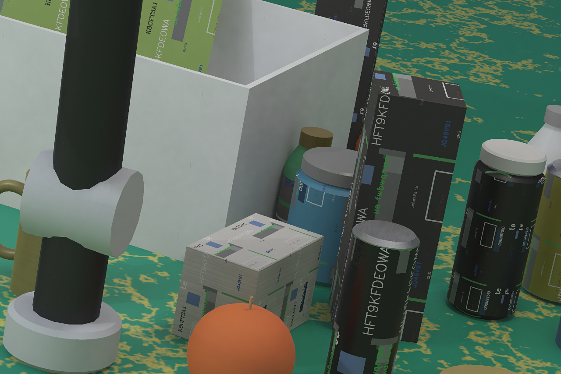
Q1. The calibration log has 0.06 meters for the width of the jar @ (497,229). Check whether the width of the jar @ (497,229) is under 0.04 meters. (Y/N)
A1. N

